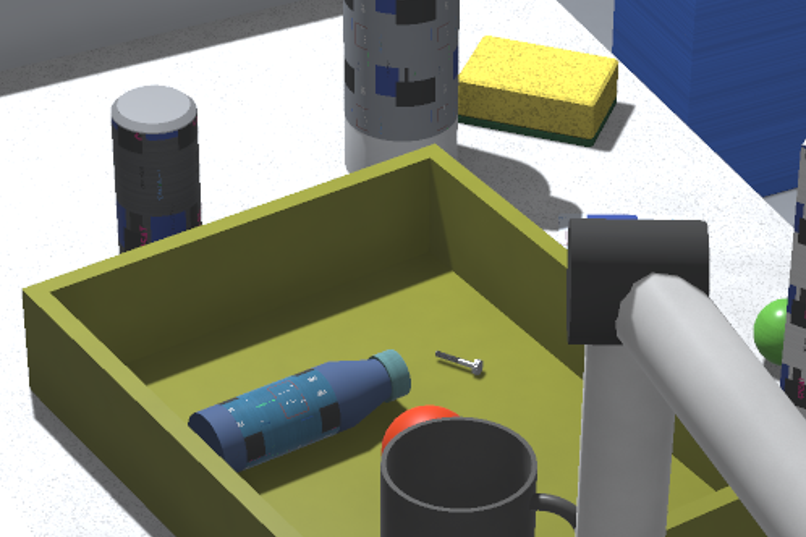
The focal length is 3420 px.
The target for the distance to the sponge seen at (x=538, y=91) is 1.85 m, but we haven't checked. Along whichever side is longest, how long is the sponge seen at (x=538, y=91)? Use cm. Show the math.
Distance: about 233.6 cm
Edges: (458, 76), (614, 105)
Span in the image = sqrt((614 - 458)^2 + (105 - 76)^2) = 159 px
Real span = distance * span in the image / focal length = 233.6 * 159 / 3420 = 10.9 cm
